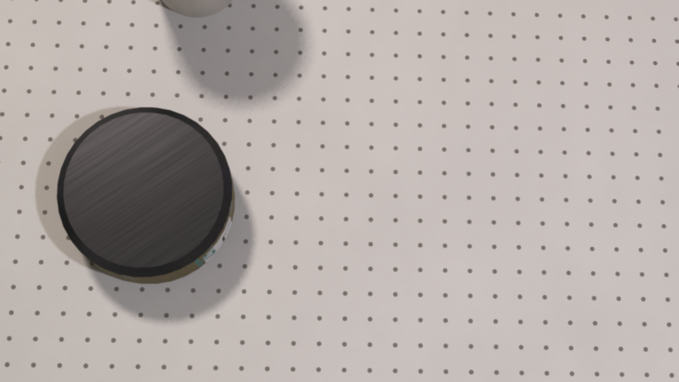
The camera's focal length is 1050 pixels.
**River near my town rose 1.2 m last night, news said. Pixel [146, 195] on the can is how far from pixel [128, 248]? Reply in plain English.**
~0.027 m

